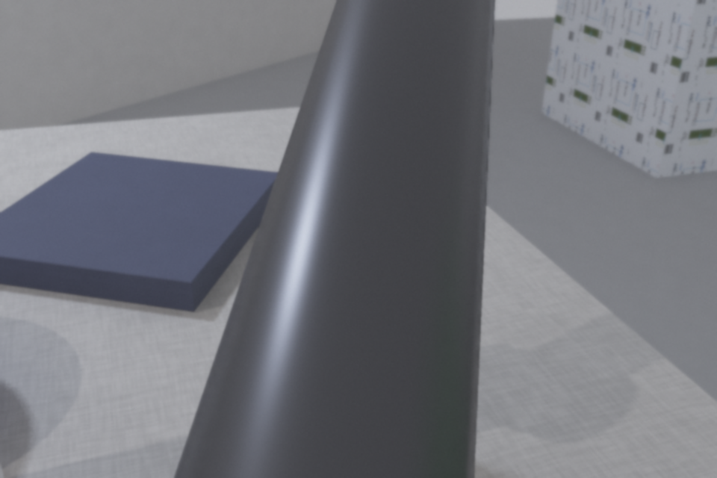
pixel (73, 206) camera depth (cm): 66.9
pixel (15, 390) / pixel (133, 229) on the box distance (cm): 18.2
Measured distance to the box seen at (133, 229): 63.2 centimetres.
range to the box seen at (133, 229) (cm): 63.2
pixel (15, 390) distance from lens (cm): 48.6
